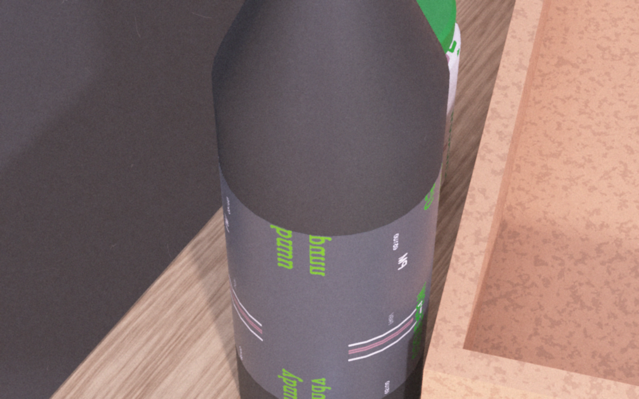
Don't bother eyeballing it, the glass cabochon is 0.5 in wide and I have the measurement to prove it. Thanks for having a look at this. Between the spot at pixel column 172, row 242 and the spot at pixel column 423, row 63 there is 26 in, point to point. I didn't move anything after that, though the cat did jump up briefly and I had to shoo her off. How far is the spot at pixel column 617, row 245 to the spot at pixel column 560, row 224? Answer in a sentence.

The distance from the spot at pixel column 617, row 245 to the spot at pixel column 560, row 224 is 1 in.

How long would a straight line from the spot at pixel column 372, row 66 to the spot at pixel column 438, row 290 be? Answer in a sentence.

The vector from the spot at pixel column 372, row 66 to the spot at pixel column 438, row 290 has a length of 8.8 in.

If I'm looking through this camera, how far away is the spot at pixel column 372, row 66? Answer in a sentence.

The spot at pixel column 372, row 66 is at a depth of 16.8 in.

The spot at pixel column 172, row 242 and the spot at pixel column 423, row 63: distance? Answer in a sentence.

Between the spot at pixel column 172, row 242 and the spot at pixel column 423, row 63, the distance is 26 in.

